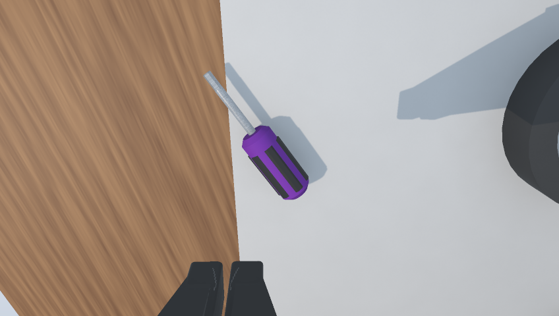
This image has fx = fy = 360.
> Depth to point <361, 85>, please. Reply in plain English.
Around 201 mm.
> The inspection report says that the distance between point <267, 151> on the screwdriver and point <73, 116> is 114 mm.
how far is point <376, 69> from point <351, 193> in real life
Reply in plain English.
77 mm
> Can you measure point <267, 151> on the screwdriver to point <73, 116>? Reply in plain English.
114 mm
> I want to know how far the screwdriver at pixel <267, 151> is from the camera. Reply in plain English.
That's 192 mm.
